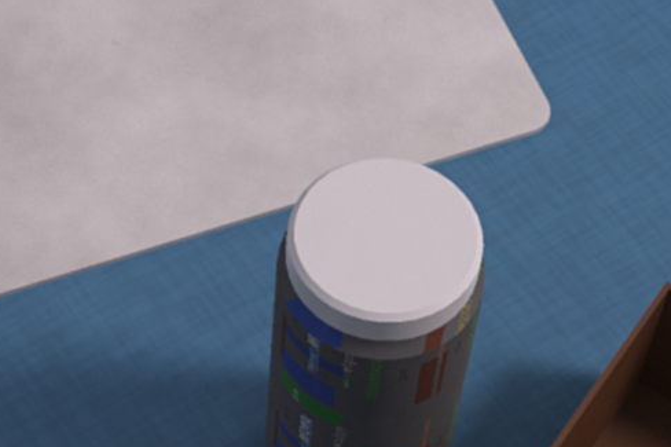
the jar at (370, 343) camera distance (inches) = 28
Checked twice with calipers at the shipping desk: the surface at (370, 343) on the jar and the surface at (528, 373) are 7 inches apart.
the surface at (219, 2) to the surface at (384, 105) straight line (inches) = 4
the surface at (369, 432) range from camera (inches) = 32
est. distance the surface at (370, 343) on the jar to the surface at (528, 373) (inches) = 7
